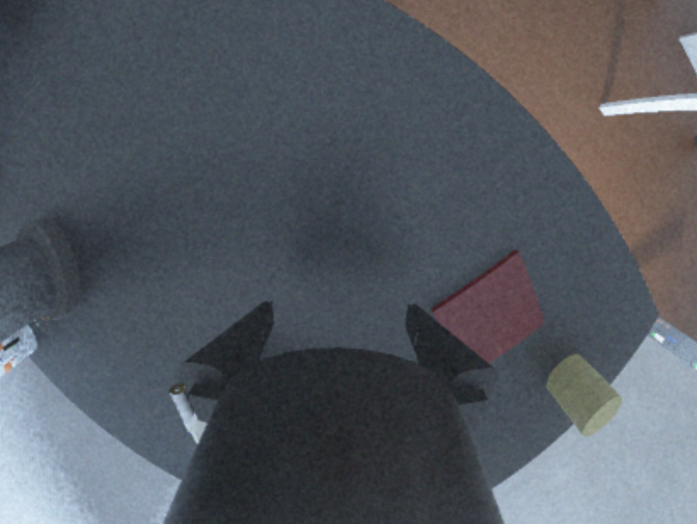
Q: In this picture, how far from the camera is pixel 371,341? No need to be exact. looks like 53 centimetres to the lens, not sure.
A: 18 centimetres
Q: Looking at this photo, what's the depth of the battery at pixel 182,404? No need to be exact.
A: 19 centimetres
